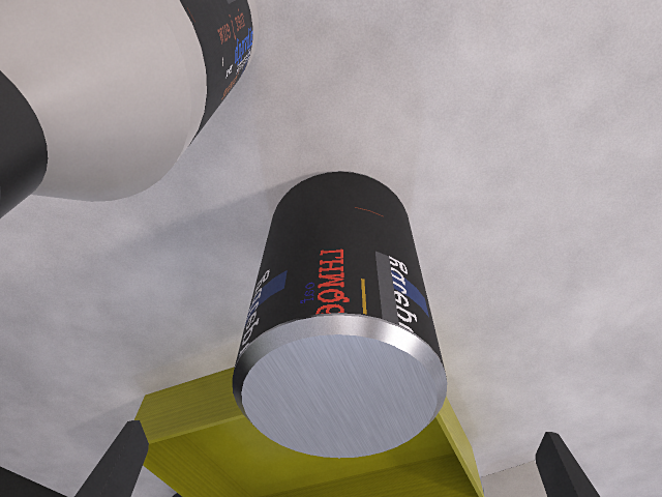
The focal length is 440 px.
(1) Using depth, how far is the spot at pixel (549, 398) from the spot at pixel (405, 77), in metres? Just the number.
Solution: 0.252
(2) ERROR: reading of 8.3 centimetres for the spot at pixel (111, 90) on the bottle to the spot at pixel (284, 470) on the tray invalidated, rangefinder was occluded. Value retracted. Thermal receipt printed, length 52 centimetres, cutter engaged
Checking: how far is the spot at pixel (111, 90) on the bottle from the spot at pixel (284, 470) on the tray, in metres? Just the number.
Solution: 0.361
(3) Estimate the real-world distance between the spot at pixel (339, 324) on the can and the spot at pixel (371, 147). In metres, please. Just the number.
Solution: 0.11
